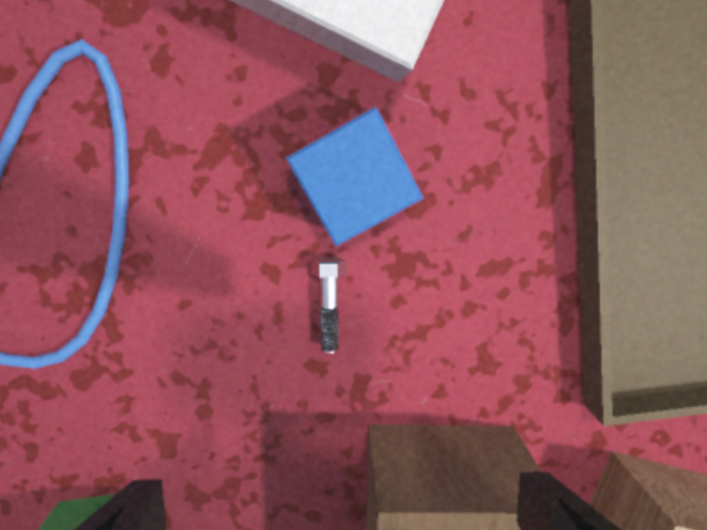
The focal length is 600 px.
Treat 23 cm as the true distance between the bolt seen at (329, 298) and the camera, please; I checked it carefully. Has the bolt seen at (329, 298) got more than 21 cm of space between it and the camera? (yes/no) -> Yes.
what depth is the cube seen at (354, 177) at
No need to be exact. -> 20 cm.
